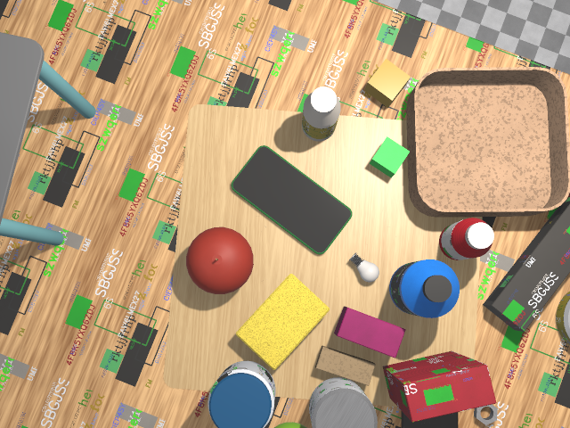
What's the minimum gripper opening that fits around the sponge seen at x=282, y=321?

Looks like 6.7 centimeters.

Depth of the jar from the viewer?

I'd say 81.2 centimeters.

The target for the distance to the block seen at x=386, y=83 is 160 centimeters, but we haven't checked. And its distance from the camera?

That's 93.4 centimeters.

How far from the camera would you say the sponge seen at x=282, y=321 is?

It's roughly 91.1 centimeters from the lens.

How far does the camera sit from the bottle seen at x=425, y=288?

Roughly 80.2 centimeters.

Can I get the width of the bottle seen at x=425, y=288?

Around 6.5 centimeters across.

